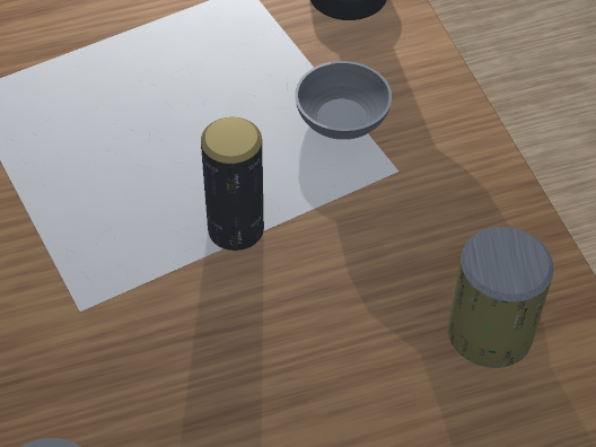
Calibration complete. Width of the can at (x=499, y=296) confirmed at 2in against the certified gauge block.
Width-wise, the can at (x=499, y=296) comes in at 2in.
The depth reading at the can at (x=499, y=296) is 26in.
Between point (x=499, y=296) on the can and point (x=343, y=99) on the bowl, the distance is 10in.
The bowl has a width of 3in.
